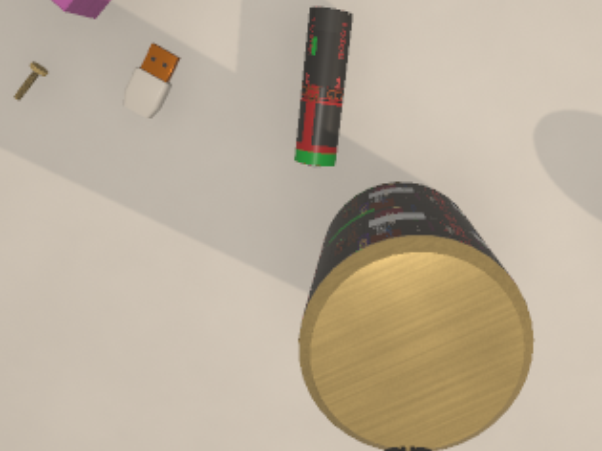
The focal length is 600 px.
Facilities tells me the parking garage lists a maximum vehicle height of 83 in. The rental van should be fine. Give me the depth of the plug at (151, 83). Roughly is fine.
11 in

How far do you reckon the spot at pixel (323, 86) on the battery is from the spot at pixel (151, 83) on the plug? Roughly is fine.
3 in

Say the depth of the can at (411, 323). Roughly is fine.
7 in

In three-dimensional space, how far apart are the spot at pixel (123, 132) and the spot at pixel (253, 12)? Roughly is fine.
3 in

